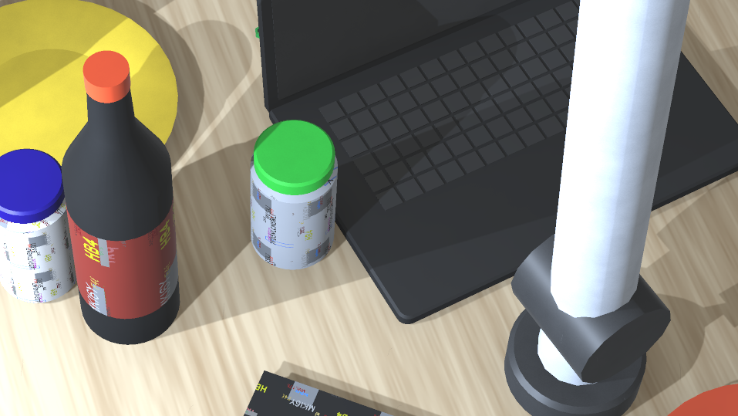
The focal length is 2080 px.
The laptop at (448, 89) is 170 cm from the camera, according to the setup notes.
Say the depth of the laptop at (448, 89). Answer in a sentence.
Along the camera's viewing axis, the laptop at (448, 89) is 170 cm out.
